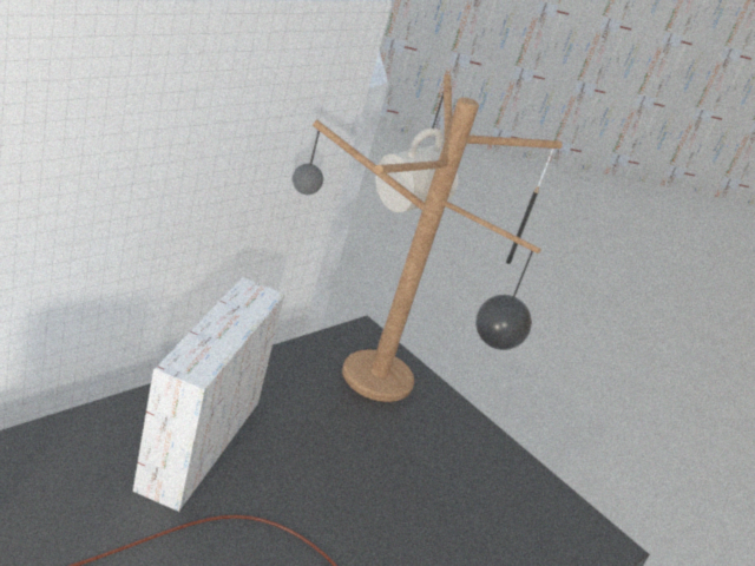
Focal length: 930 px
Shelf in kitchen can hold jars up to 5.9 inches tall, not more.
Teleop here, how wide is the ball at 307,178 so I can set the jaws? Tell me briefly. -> Close to 1.4 inches.
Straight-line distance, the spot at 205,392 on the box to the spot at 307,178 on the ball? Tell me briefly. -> Around 13.5 inches.
